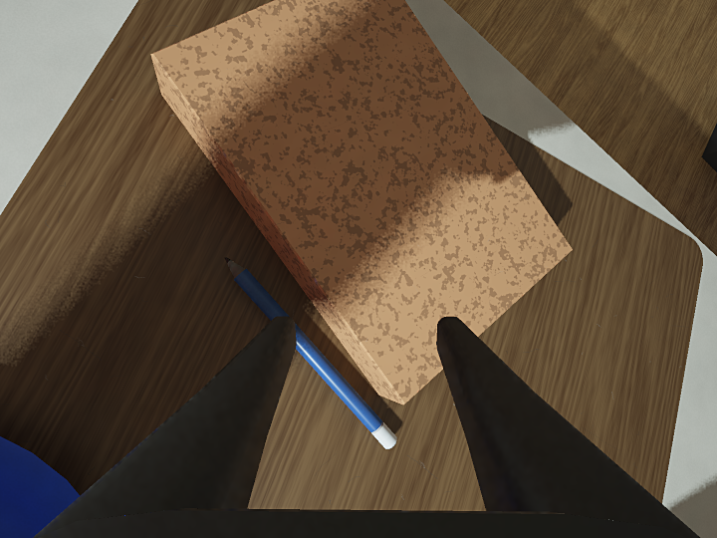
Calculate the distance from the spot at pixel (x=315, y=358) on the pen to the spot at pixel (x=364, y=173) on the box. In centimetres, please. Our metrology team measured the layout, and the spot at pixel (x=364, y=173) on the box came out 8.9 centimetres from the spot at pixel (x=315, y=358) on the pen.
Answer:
8.9 centimetres
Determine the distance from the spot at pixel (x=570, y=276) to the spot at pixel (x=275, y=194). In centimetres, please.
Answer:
18.8 centimetres
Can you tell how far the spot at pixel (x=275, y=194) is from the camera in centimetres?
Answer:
18.1 centimetres
